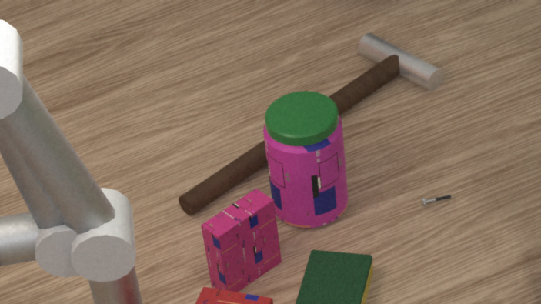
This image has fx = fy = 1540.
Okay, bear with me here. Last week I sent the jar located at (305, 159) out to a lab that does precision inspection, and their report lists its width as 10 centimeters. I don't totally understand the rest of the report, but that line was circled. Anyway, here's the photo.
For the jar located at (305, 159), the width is 10 centimeters.
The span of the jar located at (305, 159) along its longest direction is 18 centimeters.
